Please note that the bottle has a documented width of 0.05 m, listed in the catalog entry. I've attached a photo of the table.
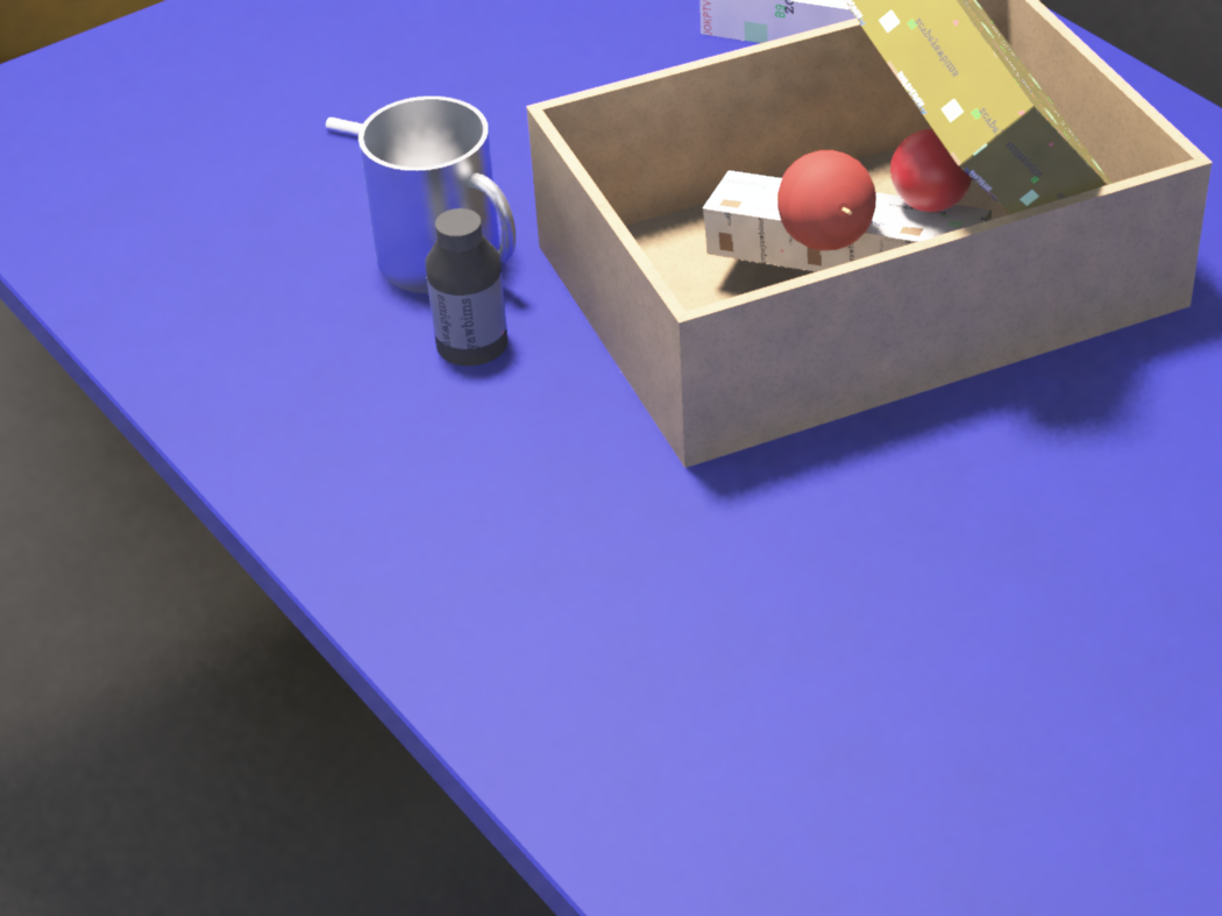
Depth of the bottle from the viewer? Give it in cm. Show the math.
Actual size = 5.0 cm (from the question)
Edge pixels: (428, 291), (502, 282)
Size in the image = sqrt((502 - 428)**2 + (291 - 282)**2) = 75 px
Focal length ~ 2310 px
Depth = focal length * actual size / size in the image = 2310 * 5.0 / 75 = 154.0 cm
